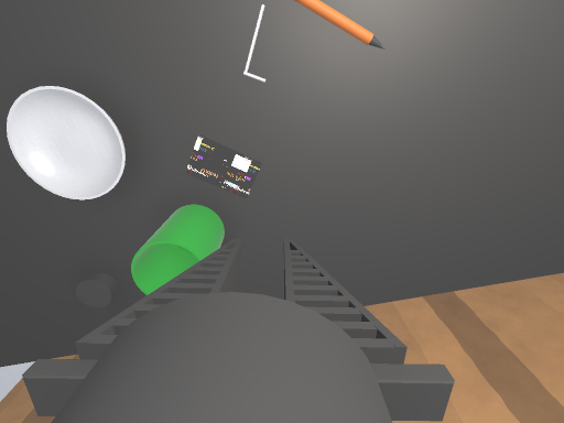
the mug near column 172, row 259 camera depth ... 36 cm
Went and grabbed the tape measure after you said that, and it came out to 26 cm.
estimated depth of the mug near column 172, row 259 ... 26 cm
